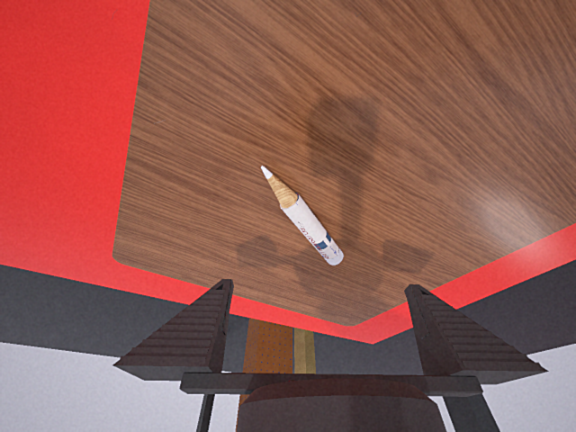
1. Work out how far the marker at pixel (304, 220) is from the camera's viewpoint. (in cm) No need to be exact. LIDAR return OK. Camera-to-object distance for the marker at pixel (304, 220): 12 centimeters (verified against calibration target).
The camera sees the marker at pixel (304, 220) at a depth of 12 centimeters.
